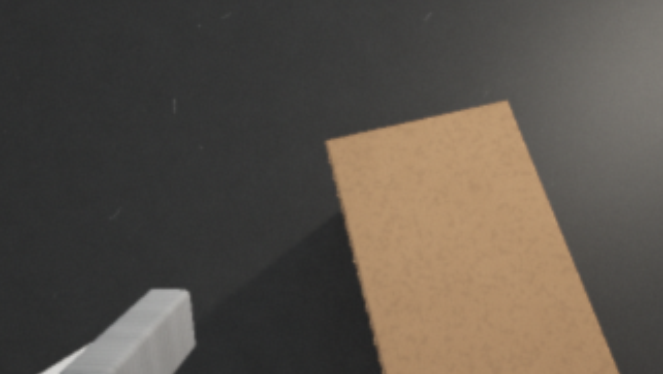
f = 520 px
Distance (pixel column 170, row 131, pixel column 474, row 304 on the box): 0.149 m.
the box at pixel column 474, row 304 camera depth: 0.132 m.
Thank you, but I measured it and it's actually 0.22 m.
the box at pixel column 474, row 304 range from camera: 0.22 m.
